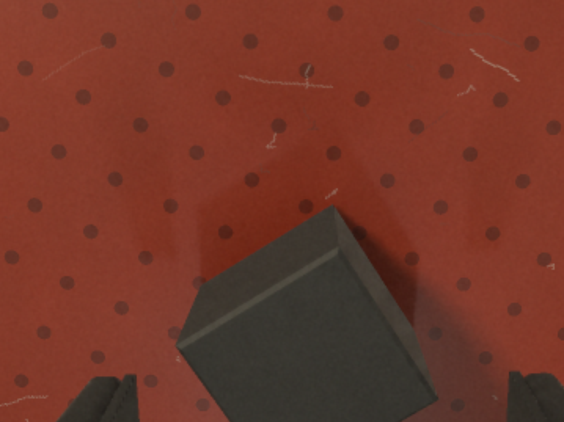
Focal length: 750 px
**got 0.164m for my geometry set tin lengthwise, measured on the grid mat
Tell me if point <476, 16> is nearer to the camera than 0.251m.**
yes

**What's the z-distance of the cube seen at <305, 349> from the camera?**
about 0.147m

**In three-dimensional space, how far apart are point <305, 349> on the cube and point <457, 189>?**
about 0.058m

